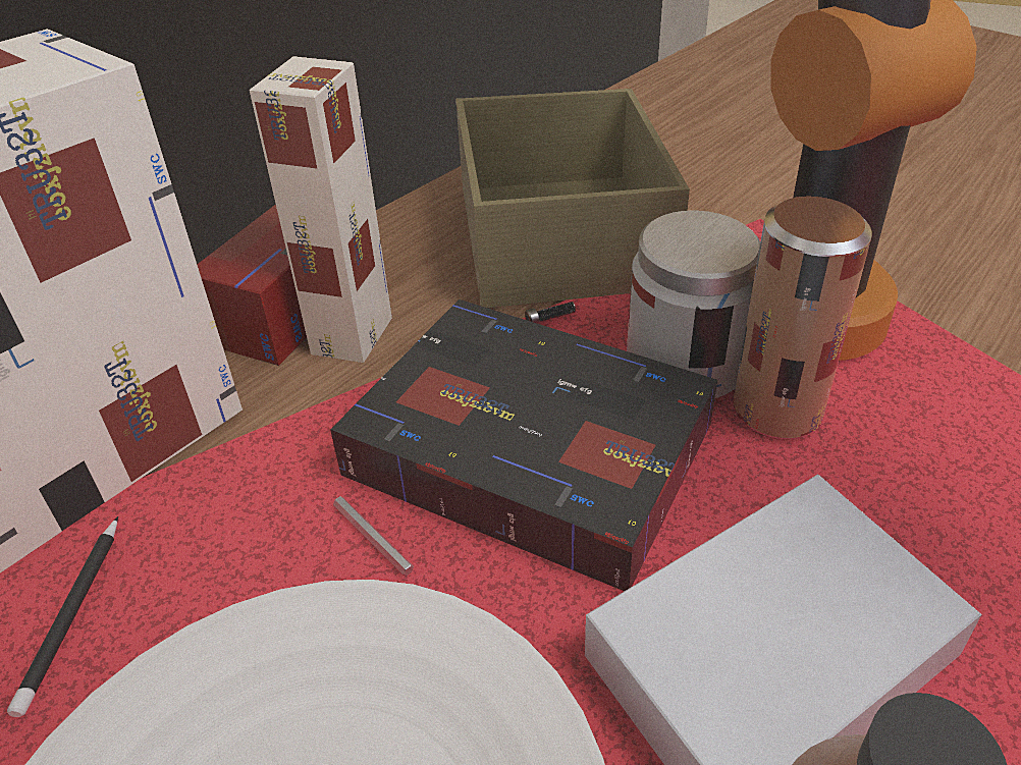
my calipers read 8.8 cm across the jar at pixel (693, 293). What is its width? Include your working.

Real size = 8.8 cm (your figure)
So the width is 8.8 cm.
